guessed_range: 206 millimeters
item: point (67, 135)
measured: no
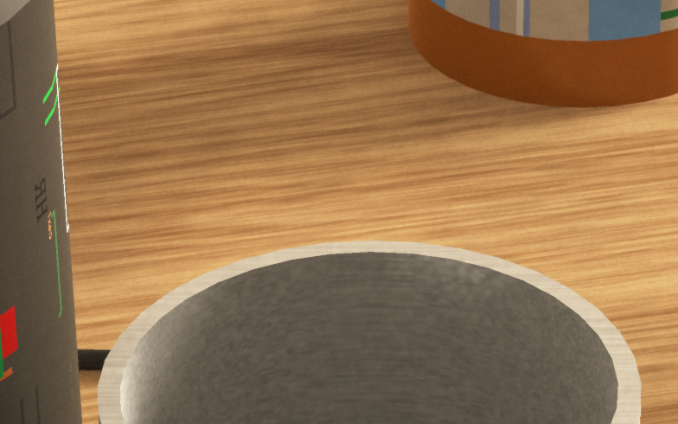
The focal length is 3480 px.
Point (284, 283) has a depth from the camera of 485 millimeters.
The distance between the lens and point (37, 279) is 479 millimeters.
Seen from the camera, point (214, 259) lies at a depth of 641 millimeters.
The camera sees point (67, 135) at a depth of 680 millimeters.
